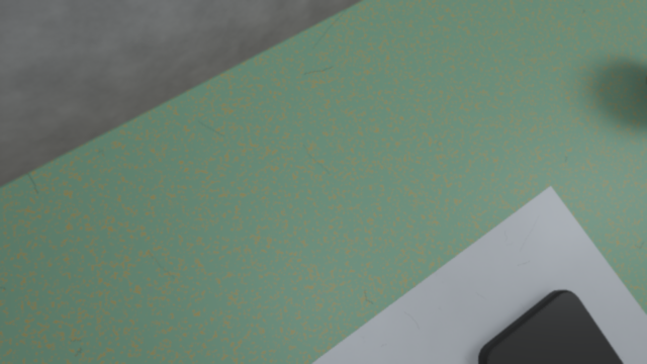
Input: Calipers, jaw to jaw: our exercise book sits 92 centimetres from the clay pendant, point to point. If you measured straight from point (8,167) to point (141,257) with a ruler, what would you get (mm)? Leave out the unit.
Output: 487
